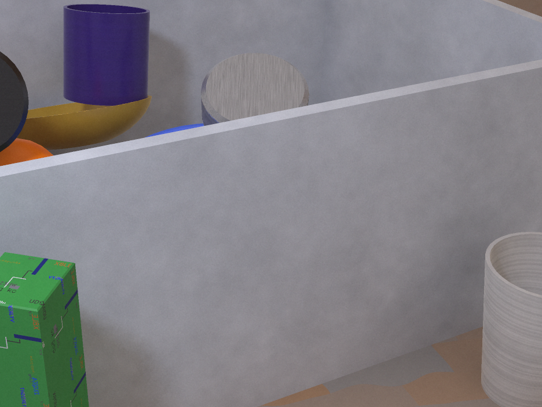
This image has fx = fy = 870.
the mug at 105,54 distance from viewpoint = 28.7in.
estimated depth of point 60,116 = 27.9in.
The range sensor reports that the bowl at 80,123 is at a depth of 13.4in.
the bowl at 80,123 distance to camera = 13.4in.
